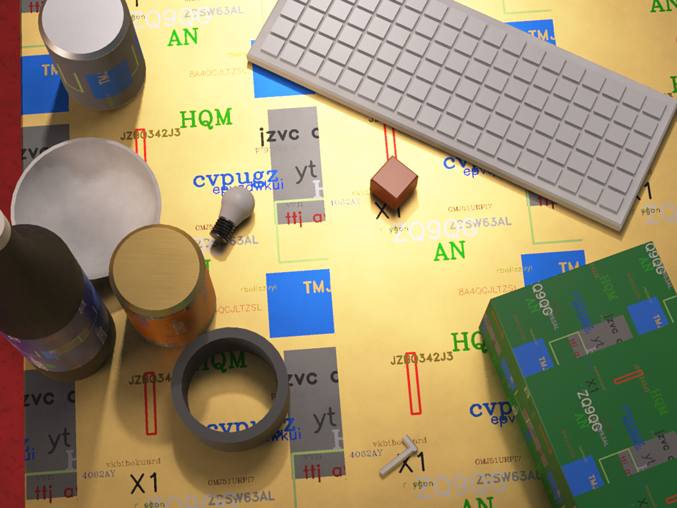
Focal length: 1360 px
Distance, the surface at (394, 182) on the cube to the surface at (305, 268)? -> 10.4 cm.
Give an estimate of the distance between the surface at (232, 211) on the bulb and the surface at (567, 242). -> 28.5 cm.
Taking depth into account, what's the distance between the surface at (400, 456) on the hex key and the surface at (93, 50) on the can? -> 40.9 cm.
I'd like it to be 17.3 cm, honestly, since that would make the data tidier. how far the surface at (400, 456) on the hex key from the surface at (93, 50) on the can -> 40.9 cm.
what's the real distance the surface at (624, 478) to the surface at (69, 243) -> 49.6 cm.
